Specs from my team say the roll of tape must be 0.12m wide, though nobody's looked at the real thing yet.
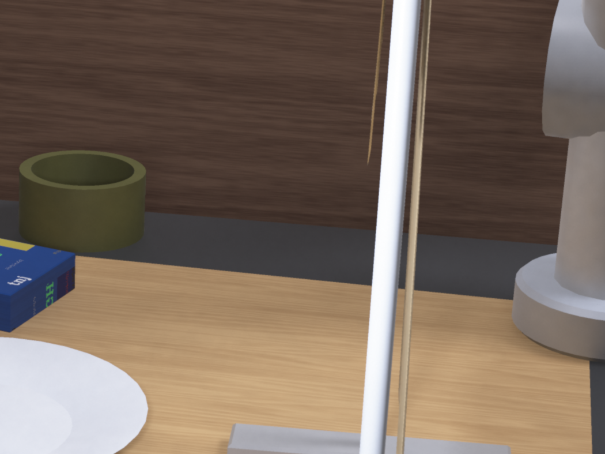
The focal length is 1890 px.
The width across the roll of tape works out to 0.09m.
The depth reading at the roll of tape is 1.36m.
